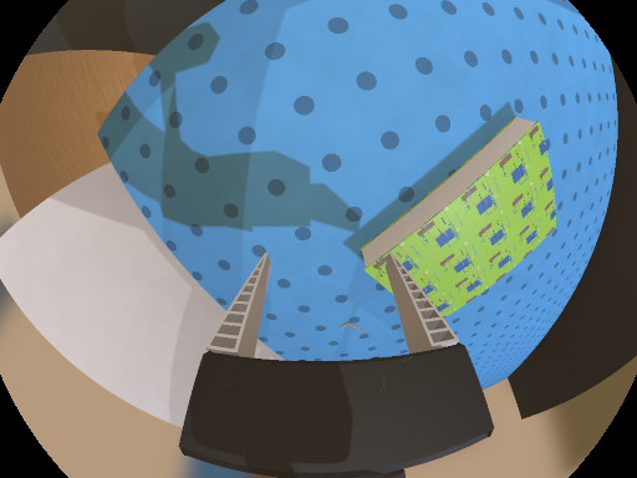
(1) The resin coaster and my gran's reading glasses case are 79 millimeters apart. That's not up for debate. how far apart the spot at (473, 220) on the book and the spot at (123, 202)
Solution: Just about 540 millimeters.
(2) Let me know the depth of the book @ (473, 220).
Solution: Its depth is about 168 millimeters.
